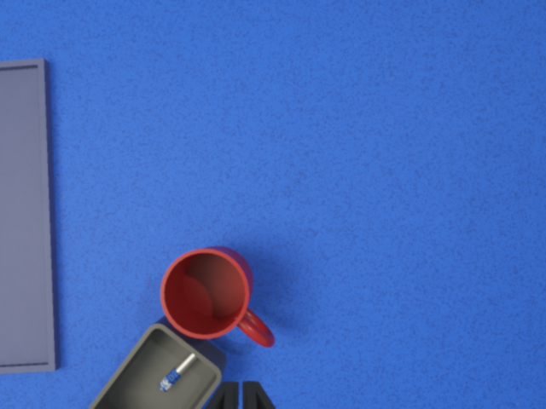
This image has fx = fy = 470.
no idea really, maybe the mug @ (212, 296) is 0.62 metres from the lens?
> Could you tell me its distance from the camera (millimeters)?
about 439 mm
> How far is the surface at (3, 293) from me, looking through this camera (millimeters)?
about 440 mm
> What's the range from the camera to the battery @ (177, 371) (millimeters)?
about 425 mm
